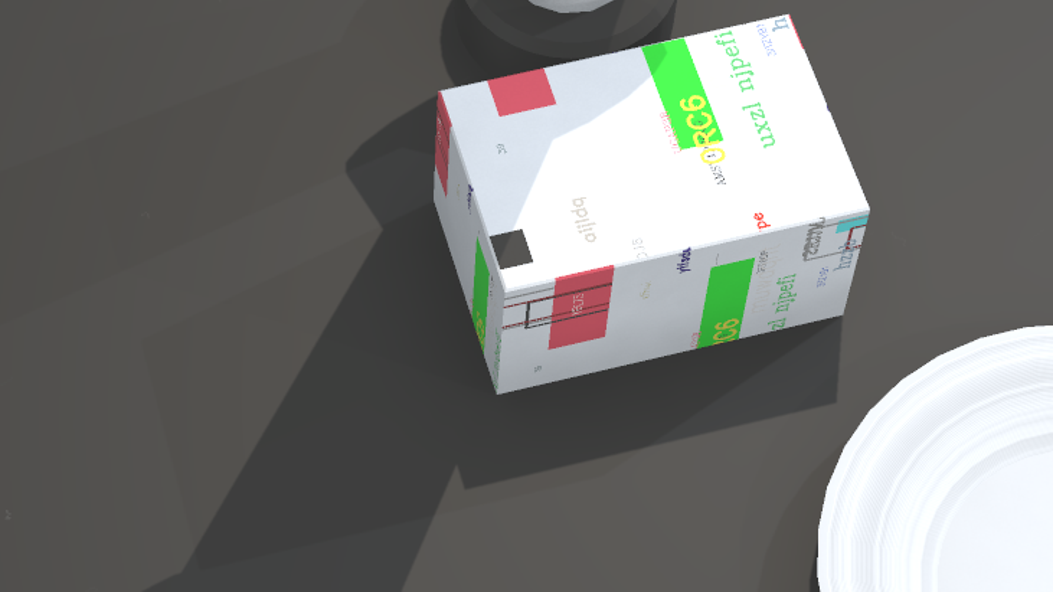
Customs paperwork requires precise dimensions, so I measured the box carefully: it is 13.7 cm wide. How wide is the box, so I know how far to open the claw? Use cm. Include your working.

Actual span = 13.7 cm (from the question)
Answer: 13.7 cm
